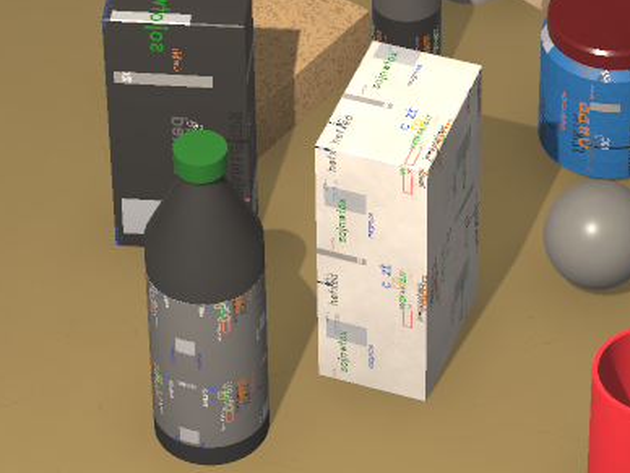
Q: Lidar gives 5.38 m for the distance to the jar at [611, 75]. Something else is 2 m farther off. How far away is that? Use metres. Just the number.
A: 7.38
